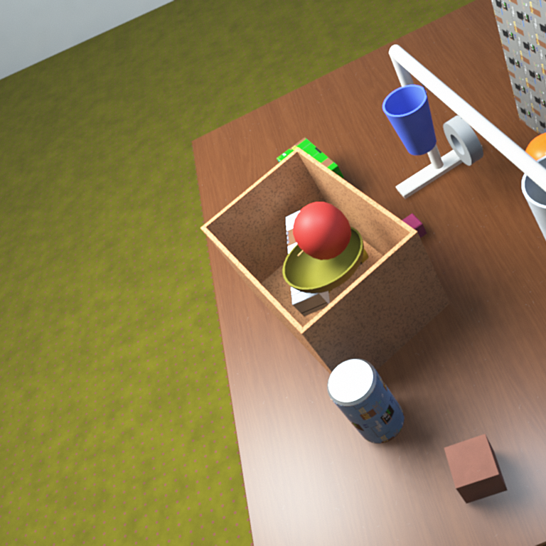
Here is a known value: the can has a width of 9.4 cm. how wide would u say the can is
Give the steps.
Physical size ≈ 9.4 cm (your figure)
Answer: 9.4 cm
